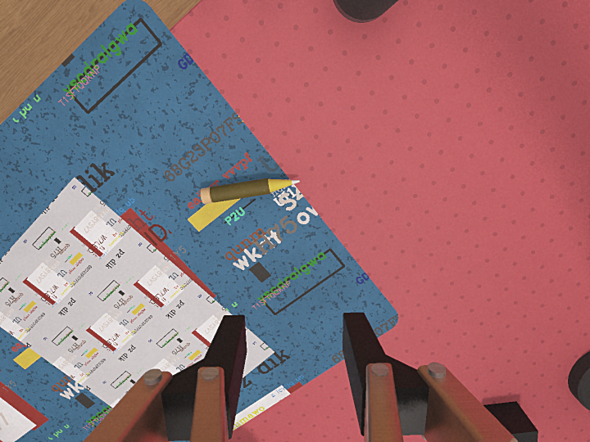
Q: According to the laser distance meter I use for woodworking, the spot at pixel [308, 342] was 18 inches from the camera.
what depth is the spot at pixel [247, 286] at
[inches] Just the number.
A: 17
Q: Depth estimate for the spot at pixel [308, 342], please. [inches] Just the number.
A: 18
